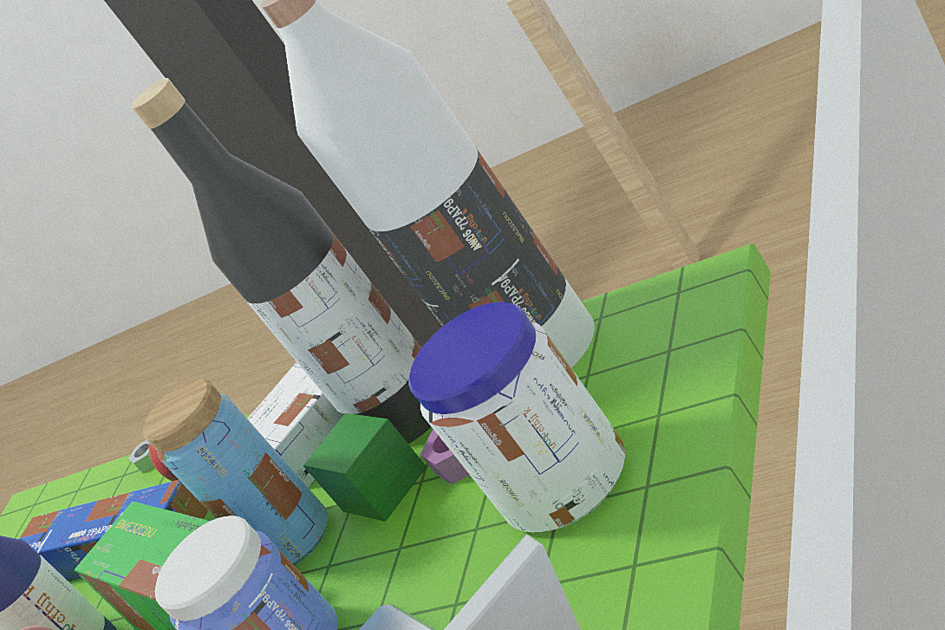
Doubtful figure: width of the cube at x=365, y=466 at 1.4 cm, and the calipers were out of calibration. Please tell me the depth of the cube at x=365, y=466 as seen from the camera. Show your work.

True size ≈ 6.8 cm
Edges: (327, 434), (404, 496)
Size in the image = √((404 − 327)² + (496 − 434)²) = 99 px
Focal length ≈ 1390 px
Depth = focal length × true size ÷ size in the image = 1390 × 6.8 ÷ 99 = 95.5 cm
